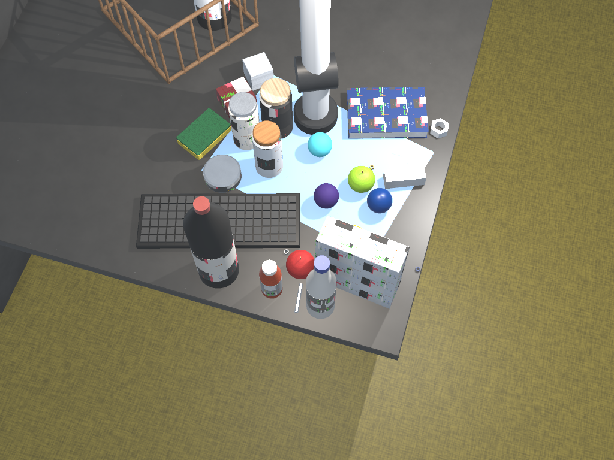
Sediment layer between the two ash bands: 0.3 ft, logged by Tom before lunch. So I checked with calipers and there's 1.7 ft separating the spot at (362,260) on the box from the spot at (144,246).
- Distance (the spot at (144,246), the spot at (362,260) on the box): 1.7 ft
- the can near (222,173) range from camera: 6.1 ft
